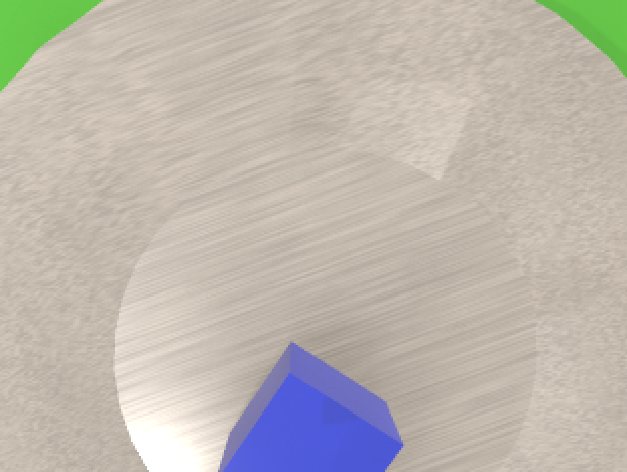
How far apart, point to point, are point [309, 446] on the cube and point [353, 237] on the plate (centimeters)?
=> About 6.8cm
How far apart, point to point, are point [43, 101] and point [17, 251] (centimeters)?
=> About 4.3cm
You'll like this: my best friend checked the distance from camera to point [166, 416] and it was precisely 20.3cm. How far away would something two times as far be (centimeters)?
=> 40.6cm
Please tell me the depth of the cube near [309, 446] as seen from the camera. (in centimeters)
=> About 16.6cm
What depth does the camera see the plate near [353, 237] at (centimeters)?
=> About 20.1cm
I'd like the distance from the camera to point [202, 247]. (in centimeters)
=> About 20cm
